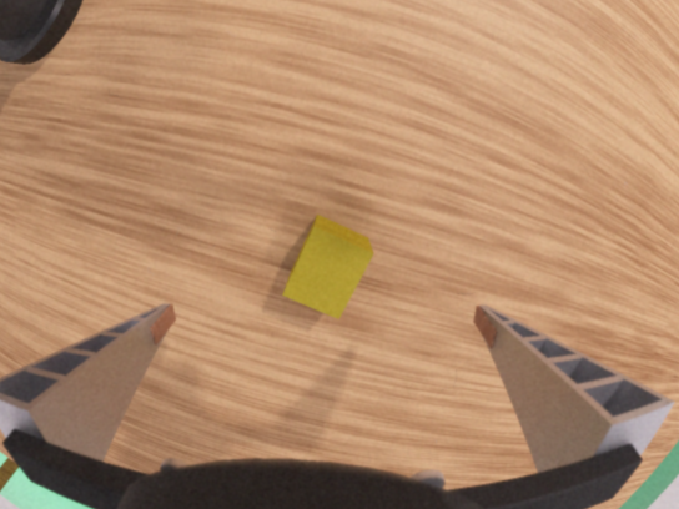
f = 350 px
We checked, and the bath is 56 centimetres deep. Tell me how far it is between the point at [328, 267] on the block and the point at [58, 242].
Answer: about 19 centimetres
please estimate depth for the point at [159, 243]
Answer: about 18.5 centimetres
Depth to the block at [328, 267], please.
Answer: about 15.9 centimetres
